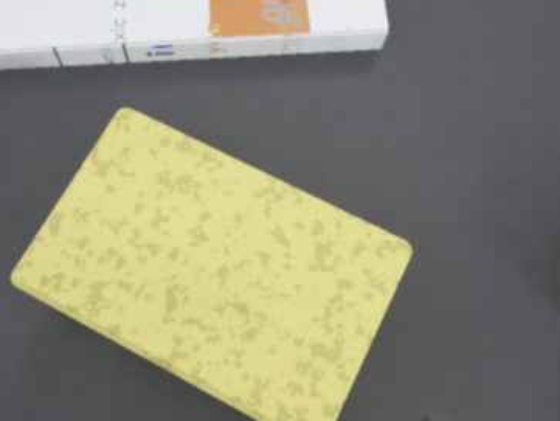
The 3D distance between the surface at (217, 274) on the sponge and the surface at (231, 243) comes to 0.4in.
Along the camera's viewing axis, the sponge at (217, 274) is 5.6in out.
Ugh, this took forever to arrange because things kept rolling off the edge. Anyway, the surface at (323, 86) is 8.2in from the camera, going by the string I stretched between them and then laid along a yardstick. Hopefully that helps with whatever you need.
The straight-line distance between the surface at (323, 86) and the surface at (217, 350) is 4.6in.
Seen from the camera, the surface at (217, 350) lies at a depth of 5.3in.
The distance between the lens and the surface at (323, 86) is 8.2in.
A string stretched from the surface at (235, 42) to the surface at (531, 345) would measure 5.9in.
